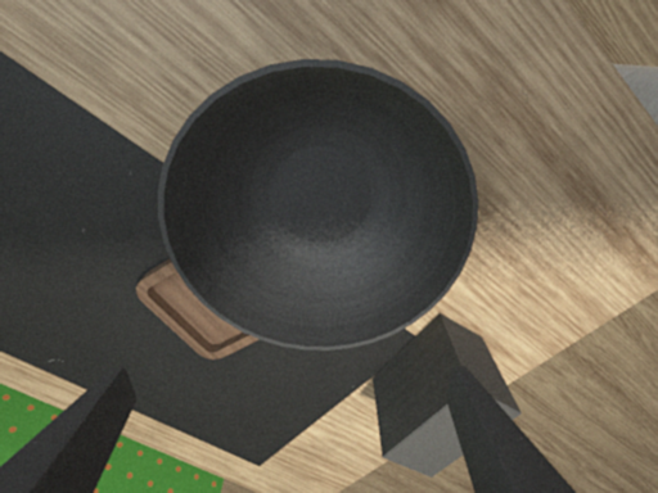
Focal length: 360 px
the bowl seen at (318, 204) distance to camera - 10 inches
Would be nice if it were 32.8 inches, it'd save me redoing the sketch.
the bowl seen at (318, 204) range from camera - 10 inches
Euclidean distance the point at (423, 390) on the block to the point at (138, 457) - 24.5 inches
